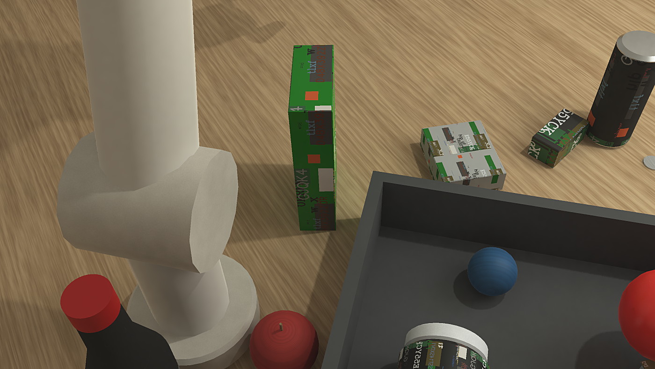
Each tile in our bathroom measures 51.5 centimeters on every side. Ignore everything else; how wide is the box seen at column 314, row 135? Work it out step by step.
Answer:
Distance ≈ 57.9 cm
Edge pixels: (290, 138), (335, 137)
Span in pixels = √((335 − 290)² + (138 − 137)²) = 45 px
Focal length ≈ 630 px
Actual span = distance × span in pixels / focal length = 57.9 × 45 / 630 = 4.1 cm
